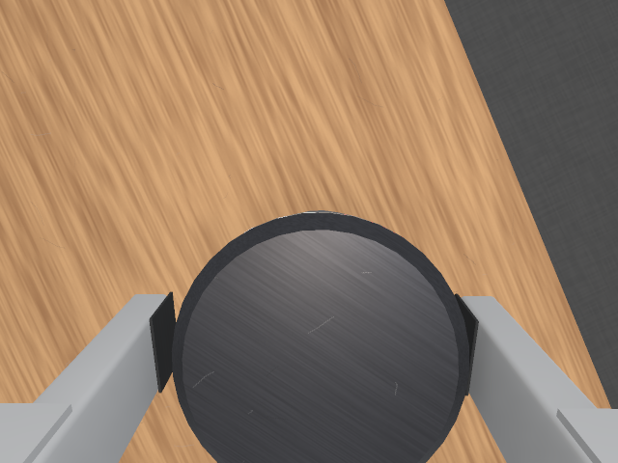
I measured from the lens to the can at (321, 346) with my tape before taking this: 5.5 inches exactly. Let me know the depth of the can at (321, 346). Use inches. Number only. 5.5
